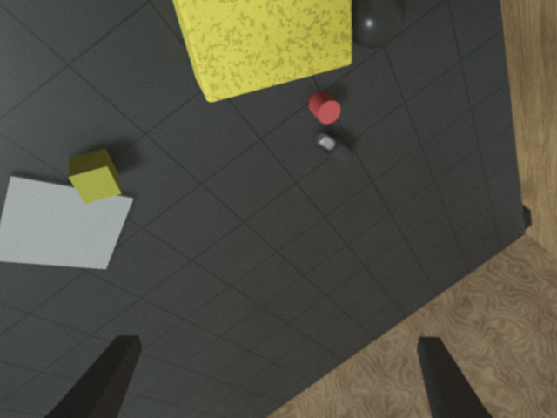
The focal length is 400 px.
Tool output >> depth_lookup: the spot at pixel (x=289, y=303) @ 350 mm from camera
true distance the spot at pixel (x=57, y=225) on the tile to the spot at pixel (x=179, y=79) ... 103 mm
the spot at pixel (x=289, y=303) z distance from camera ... 350 mm
